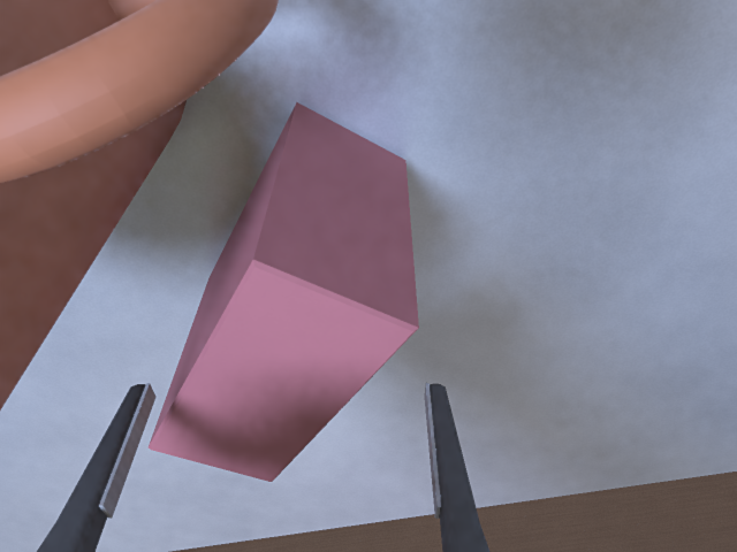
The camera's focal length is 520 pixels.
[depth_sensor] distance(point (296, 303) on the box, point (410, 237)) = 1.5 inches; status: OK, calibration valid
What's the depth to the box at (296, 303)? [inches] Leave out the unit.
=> 3.8
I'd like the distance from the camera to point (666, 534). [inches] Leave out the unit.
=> 93.7
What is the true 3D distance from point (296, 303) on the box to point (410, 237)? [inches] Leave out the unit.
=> 1.5
